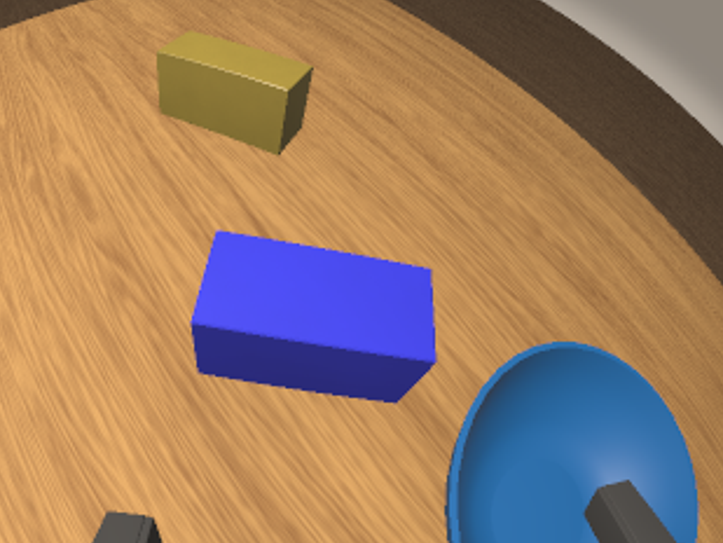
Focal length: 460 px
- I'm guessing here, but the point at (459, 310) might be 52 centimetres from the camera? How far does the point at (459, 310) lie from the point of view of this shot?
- Approx. 24.8 centimetres
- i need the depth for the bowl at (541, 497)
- Approx. 19.1 centimetres
